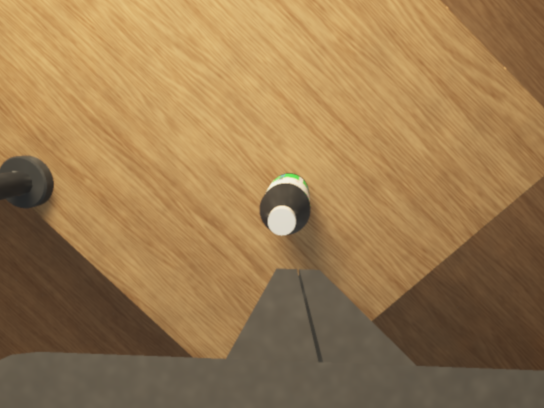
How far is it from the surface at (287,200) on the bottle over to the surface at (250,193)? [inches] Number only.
7
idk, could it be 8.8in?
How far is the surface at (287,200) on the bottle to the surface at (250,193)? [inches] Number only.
7
